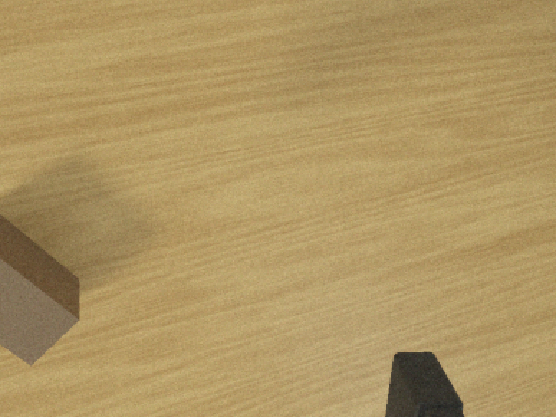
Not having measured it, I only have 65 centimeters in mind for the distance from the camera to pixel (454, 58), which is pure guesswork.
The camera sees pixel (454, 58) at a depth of 28 centimeters.
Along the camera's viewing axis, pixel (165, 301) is 25.8 centimeters out.
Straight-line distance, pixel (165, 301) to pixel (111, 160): 7.8 centimeters.
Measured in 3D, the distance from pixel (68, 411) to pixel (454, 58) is 27.5 centimeters.
